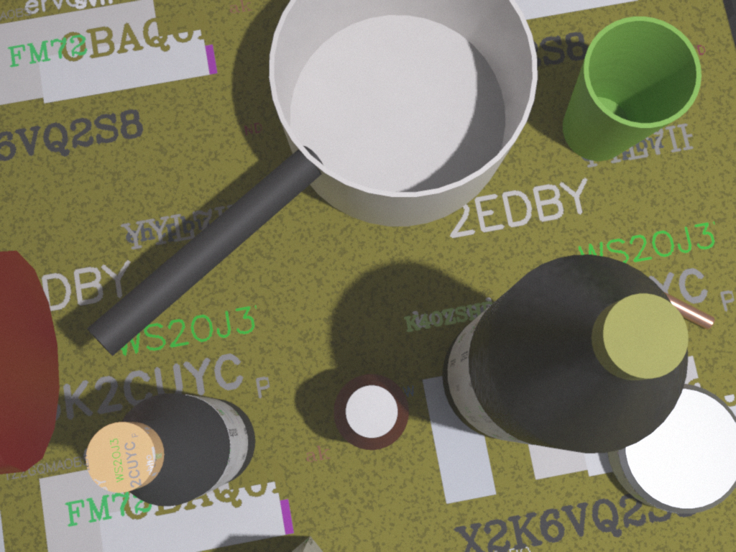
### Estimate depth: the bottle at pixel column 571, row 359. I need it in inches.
13.3

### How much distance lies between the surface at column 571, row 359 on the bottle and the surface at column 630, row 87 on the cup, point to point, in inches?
13.4

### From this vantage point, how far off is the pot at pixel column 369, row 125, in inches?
25.1

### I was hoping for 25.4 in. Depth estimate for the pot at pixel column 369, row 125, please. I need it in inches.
25.1

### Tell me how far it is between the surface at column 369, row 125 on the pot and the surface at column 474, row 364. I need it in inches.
10.2

